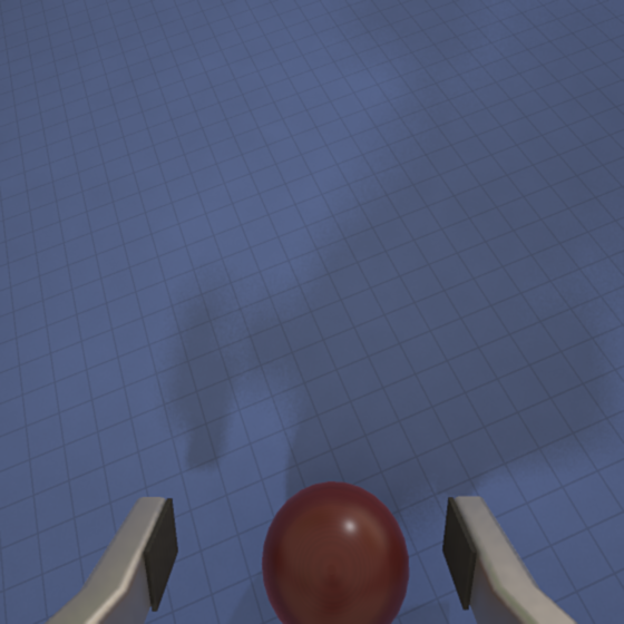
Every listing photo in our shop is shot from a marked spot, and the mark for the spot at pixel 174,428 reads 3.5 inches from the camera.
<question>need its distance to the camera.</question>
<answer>3.5 inches</answer>
